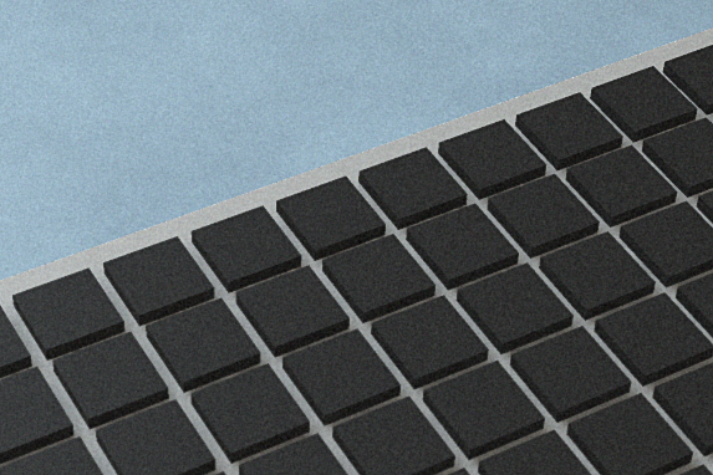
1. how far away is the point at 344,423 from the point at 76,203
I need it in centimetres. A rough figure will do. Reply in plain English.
It comes to 9 centimeters.
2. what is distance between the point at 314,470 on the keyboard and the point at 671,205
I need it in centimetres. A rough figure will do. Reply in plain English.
Roughly 10 centimeters in a straight line.
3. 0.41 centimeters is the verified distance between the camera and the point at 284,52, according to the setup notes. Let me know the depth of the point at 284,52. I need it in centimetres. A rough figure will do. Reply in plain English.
About 45 centimeters, going by the photo. Is 0.41 centimeters a typo?
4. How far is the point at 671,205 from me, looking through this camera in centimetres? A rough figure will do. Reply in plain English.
Looks like 40 centimeters.
